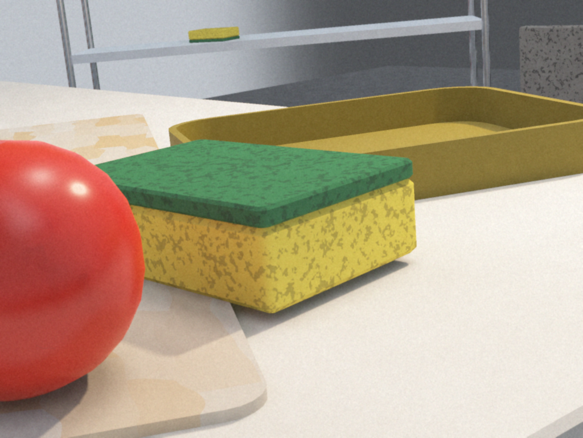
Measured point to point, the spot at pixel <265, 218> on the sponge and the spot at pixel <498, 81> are 525 centimetres apart.
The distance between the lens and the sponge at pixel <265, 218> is 25 centimetres.
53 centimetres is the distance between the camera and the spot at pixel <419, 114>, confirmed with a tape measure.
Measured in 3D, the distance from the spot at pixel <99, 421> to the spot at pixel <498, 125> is 36 centimetres.
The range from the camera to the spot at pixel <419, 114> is 53 centimetres.
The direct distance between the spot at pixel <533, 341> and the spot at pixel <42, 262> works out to 12 centimetres.
